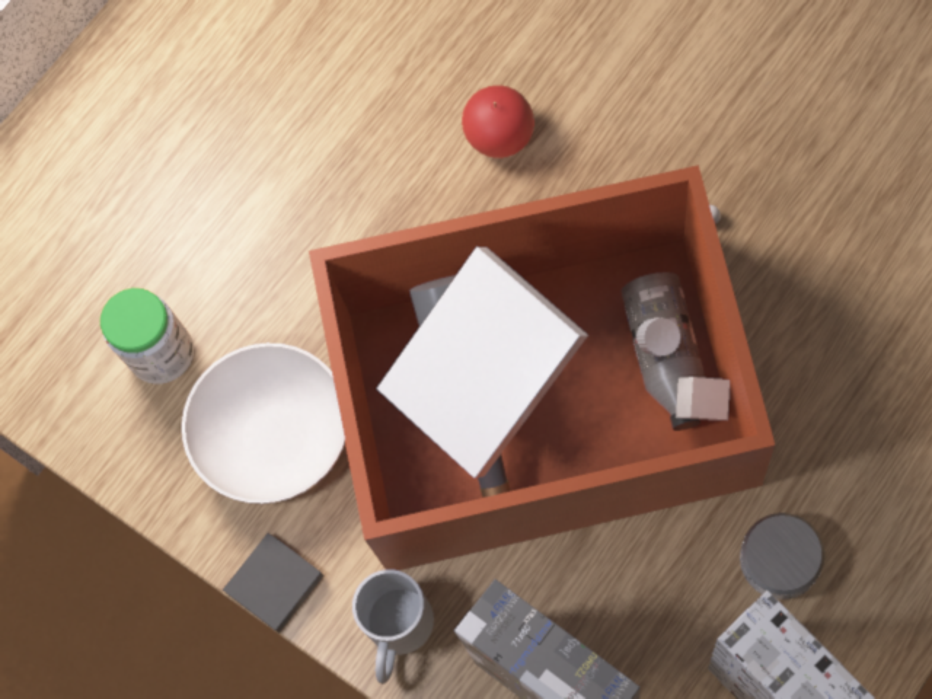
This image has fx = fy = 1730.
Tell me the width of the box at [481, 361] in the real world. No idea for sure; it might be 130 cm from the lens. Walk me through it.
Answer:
Distance from the camera ≈ 166.8 cm
Opposite edges: (425, 322), (536, 404)
Size in pixels = √((536 - 425)² + (404 - 322)²) = 138 px
Real size = distance from the camera × size in pixels / focal length = 166.8 × 138 / 1730 = 13.3 cm
